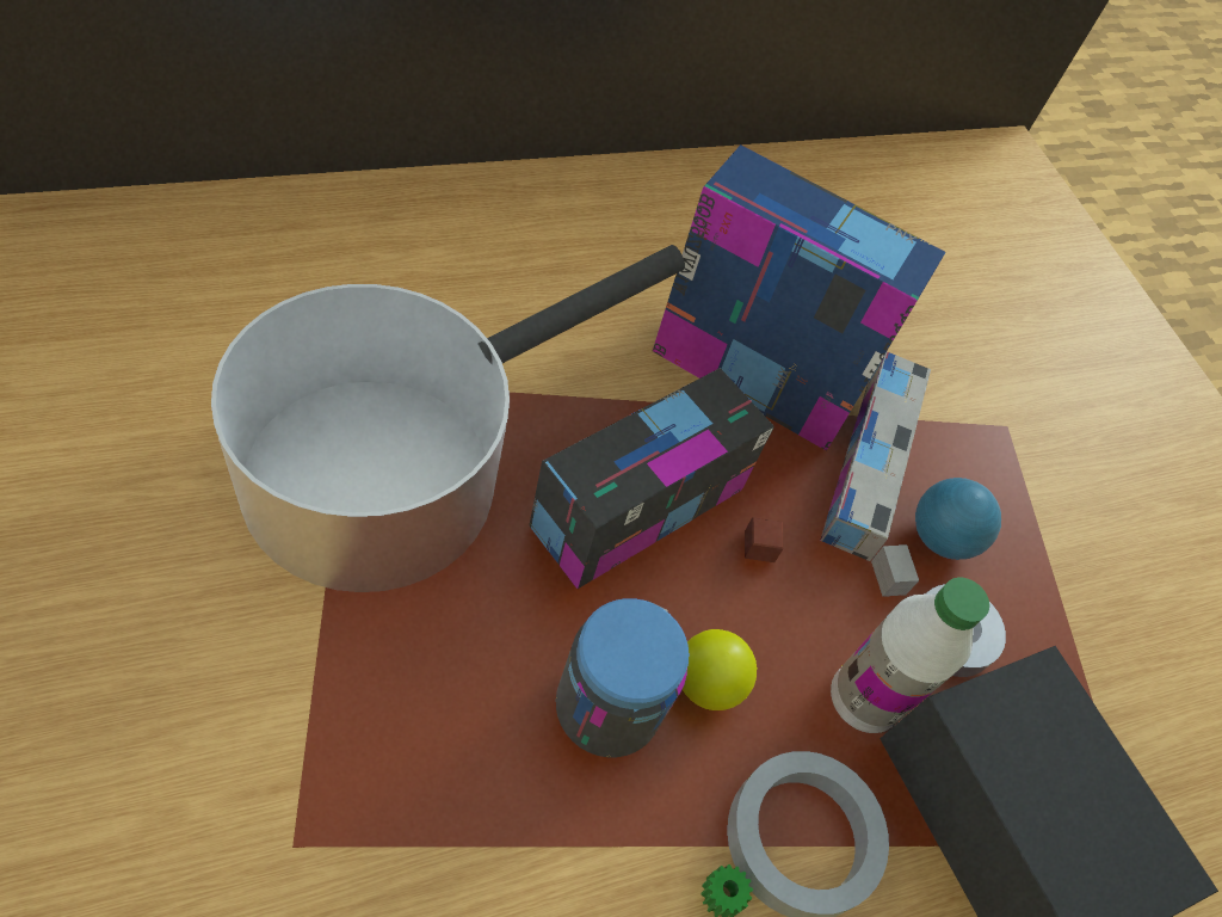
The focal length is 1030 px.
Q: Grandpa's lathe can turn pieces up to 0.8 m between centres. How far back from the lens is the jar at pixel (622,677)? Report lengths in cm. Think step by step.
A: True size ≈ 7.3 cm
Endpoints: (567, 660), (677, 696)
Apparent size = √((677 − 567)² + (696 − 660)²) = 116 px
Distance from the camera = focal length × true size / apparent size = 1030 × 7.3 / 116 = 64.8 cm
